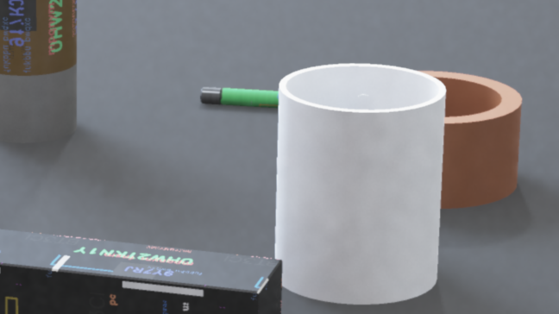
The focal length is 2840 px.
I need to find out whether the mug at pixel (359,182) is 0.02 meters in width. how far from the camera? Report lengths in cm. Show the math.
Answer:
True size ≈ 8.0 cm
Edges: (277, 180), (440, 187)
Apparent size = √((440 − 277)² + (187 − 180)²) = 163 px
Depth = focal length × true size ÷ apparent size = 2840 × 8.0 ÷ 163 = 139.4 cm
